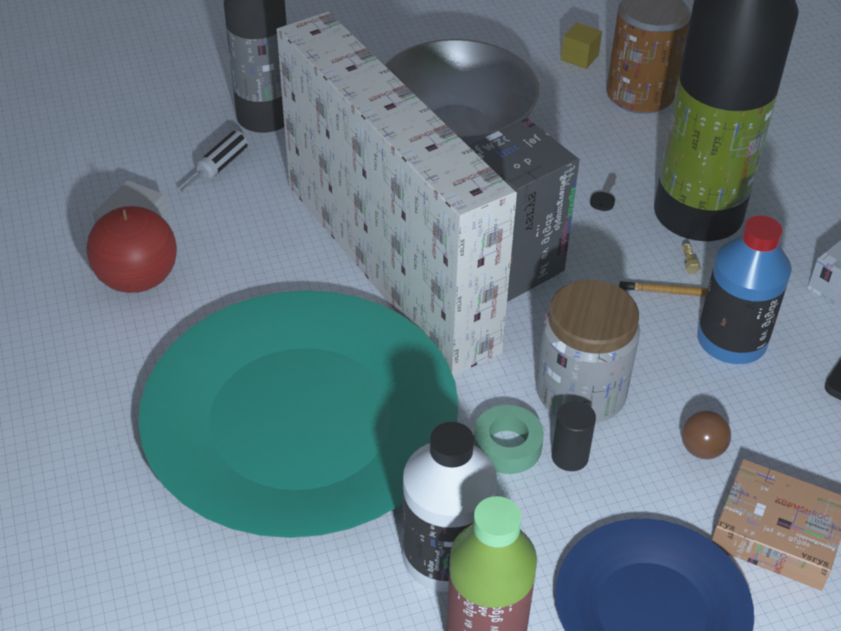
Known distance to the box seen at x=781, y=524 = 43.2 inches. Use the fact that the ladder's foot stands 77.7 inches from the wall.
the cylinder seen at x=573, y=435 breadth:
1.3 inches.
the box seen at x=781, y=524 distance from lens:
43.2 inches.
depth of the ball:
45.5 inches.
